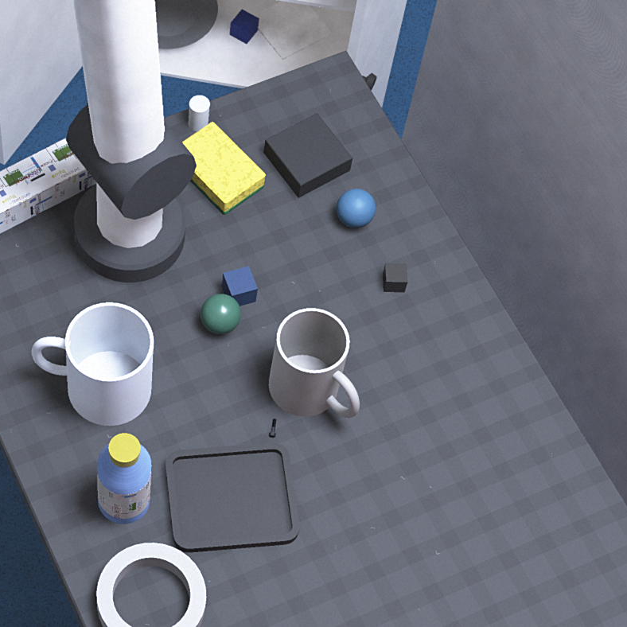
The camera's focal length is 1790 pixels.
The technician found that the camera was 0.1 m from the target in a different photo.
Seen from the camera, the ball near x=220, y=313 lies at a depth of 1.86 m.
